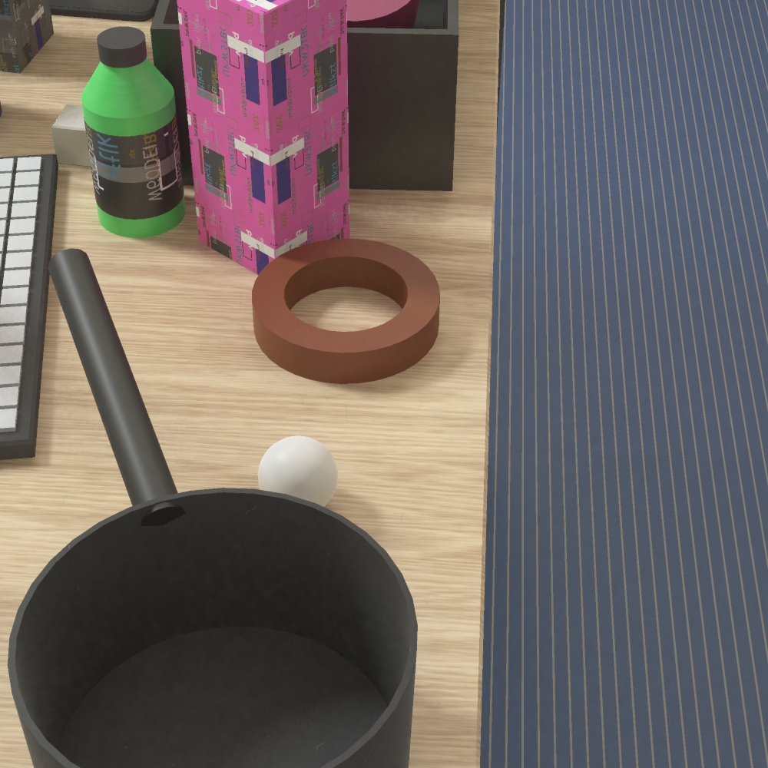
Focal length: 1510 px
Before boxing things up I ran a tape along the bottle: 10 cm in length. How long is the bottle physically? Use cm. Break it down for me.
Real size: about 10.0 cm (your figure)
There's nothing to calculate: the length is 10.0 cm.
